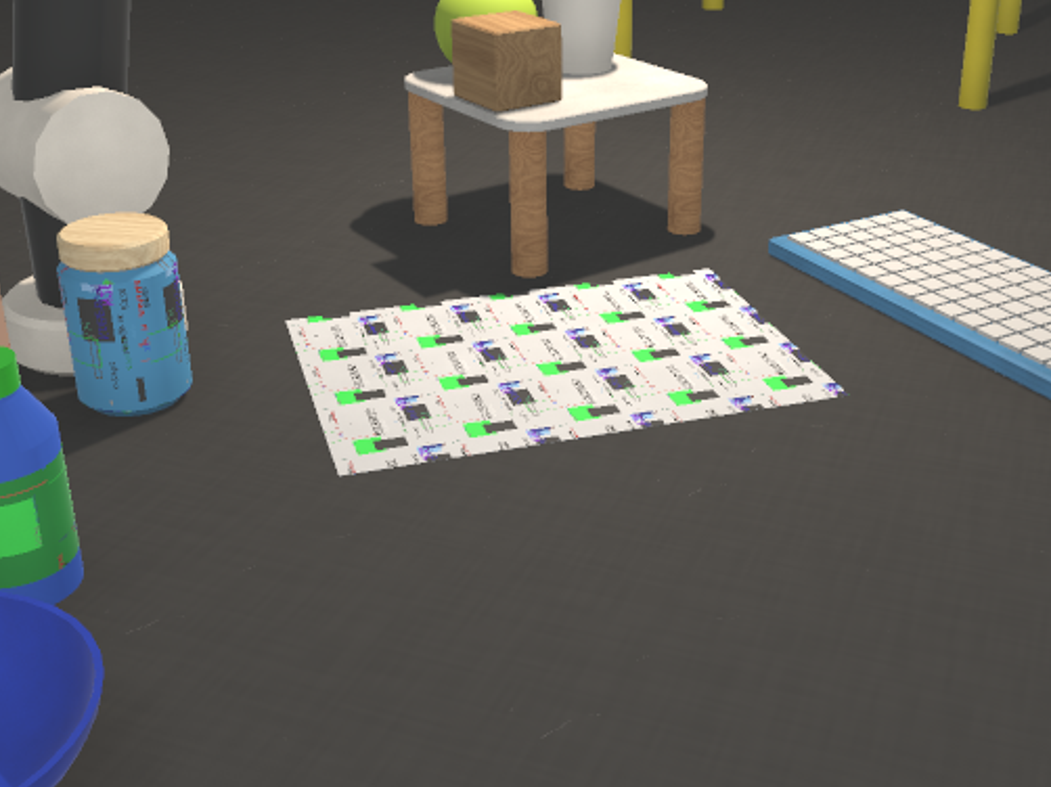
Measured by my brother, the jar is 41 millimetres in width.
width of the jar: 41 millimetres
